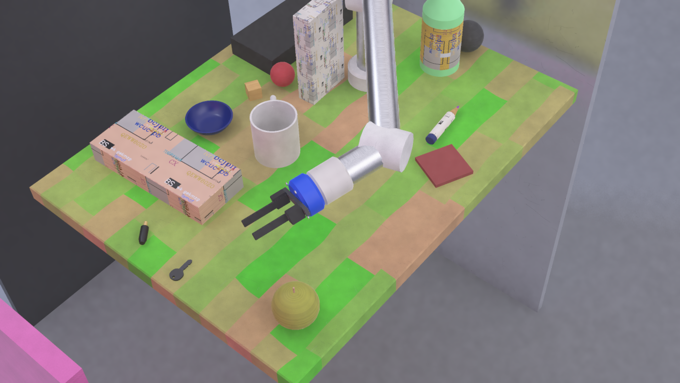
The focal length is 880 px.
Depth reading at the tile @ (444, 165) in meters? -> About 1.383 m.
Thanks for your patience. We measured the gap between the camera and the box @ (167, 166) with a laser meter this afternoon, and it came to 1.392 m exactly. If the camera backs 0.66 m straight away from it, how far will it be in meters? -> 2.052 m.
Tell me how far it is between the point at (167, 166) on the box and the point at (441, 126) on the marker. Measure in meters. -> About 0.457 m.
